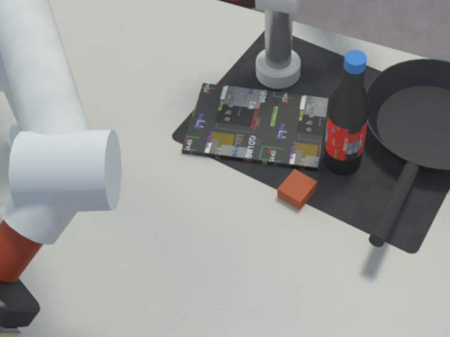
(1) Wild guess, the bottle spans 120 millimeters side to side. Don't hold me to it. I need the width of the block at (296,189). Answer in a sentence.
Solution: The width across the block at (296,189) works out to 47 millimeters.
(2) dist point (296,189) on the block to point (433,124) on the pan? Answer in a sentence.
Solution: A string stretched from point (296,189) on the block to point (433,124) on the pan would measure 275 millimeters.
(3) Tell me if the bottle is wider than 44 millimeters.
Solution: yes
